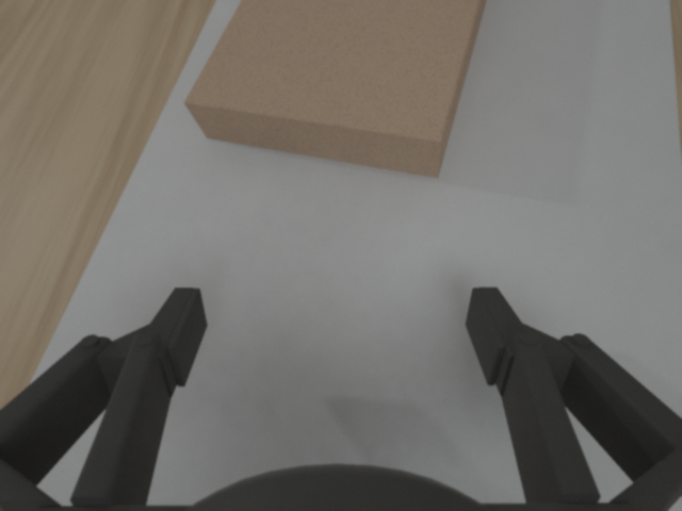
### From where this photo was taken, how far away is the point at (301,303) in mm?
181 mm.

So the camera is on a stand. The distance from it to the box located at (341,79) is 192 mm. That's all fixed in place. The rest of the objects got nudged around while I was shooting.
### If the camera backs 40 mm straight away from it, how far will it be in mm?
232 mm.

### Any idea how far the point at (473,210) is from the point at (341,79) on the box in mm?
80 mm.

